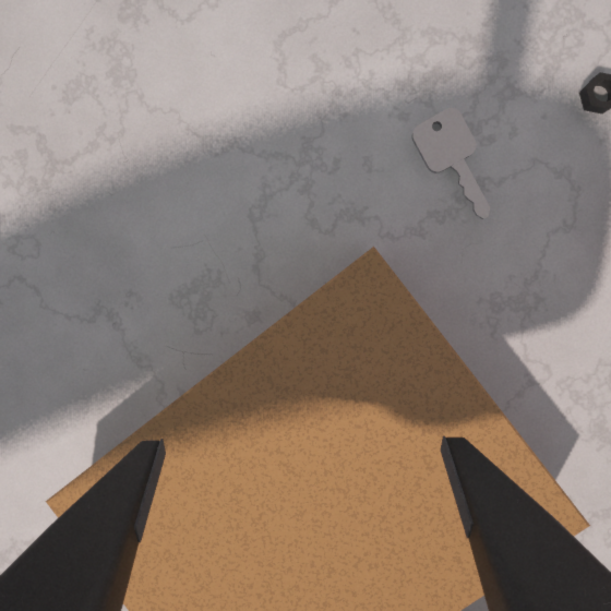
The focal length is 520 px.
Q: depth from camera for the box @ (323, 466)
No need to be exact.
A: Depth: 8 inches.
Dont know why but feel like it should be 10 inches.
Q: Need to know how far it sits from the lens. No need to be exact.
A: I'd estimate 8 inches.
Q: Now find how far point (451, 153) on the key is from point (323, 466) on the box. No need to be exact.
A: Around 5 inches, point to point.
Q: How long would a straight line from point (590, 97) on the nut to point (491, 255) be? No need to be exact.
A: Estimated: 3 inches.
